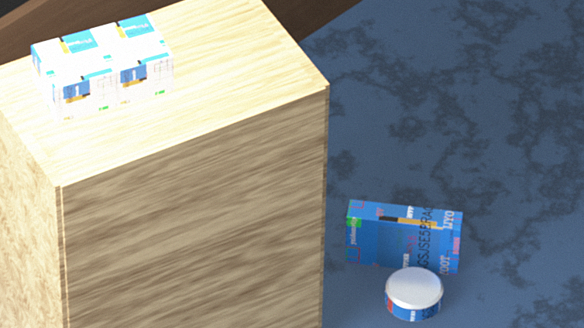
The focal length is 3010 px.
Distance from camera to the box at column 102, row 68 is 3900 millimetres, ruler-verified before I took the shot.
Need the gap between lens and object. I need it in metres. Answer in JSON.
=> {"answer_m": 3.9}
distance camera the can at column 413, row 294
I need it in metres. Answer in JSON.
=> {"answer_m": 4.37}
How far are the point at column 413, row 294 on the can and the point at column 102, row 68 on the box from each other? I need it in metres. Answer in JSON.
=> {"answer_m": 0.71}
